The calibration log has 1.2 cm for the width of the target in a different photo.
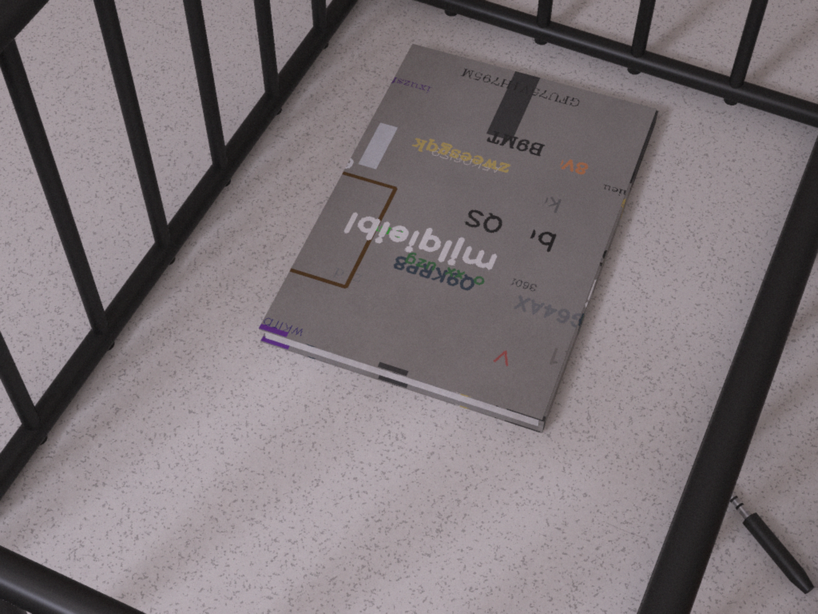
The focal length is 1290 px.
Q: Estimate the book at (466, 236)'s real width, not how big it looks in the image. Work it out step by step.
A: Distance ≈ 57.2 cm
Edge pixels: (338, 181), (598, 276)
Size in pixels = √((598 - 338)² + (276 - 181)²) = 277 px
Real size = distance · size in pixels / focal length = 57.2 · 277 / 1290 = 12.3 cm
